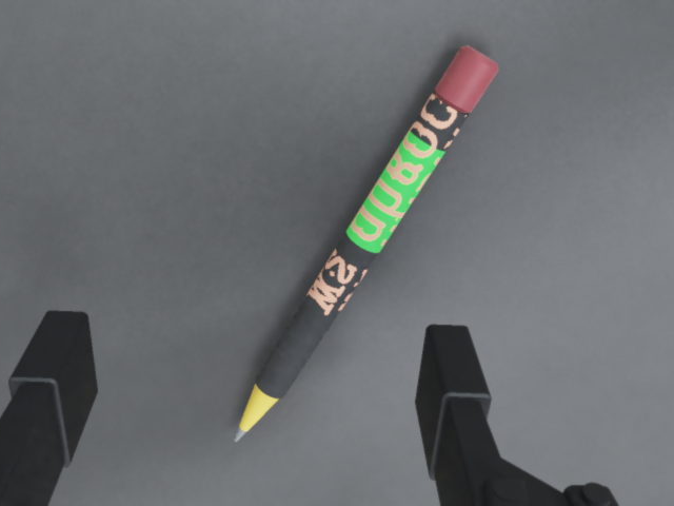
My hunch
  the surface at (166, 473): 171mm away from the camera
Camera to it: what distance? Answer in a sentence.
The depth of the surface at (166, 473) is 233mm.

